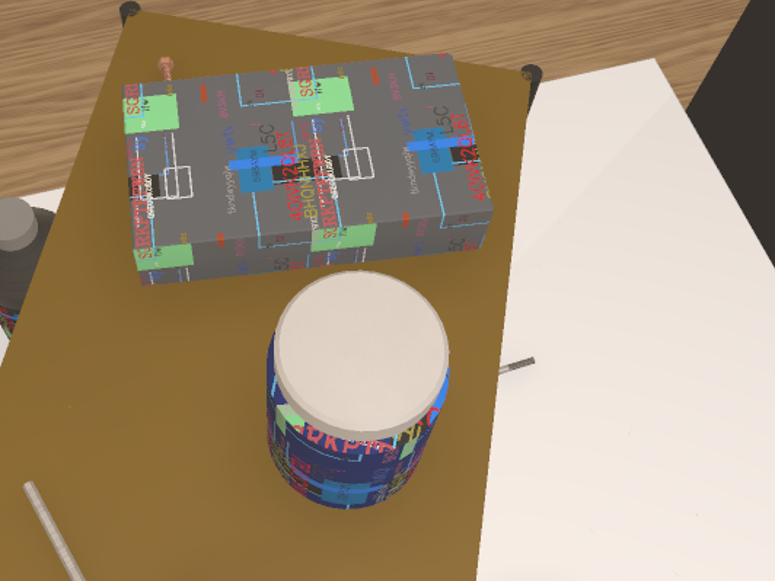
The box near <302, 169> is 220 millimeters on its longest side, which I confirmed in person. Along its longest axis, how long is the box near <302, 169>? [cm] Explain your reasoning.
Real size = 22.0 cm, as given
No estimate is needed, so the answer is 22.0 cm.
